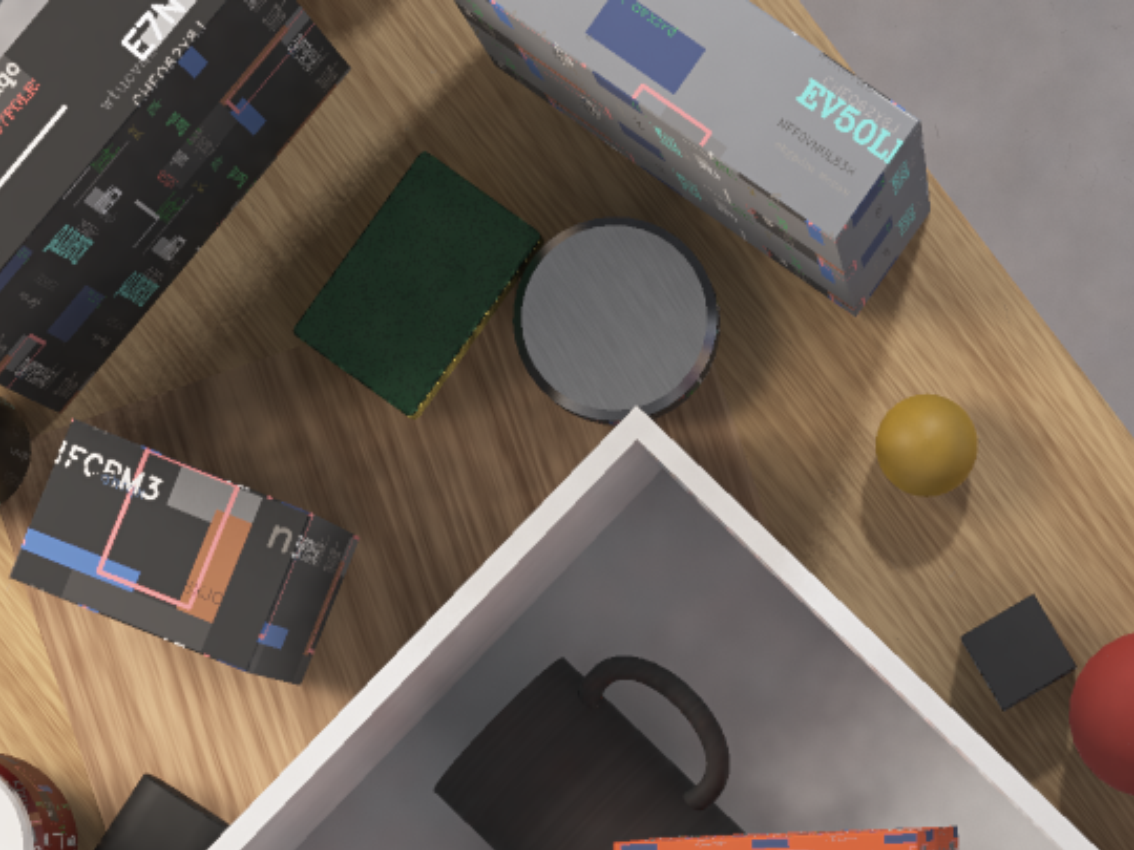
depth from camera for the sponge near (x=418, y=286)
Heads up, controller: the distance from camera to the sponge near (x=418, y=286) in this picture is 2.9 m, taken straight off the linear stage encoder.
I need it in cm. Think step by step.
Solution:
Depth ≈ 290.0 cm (from the question)
No estimate is needed, so the answer is 290.0 cm.
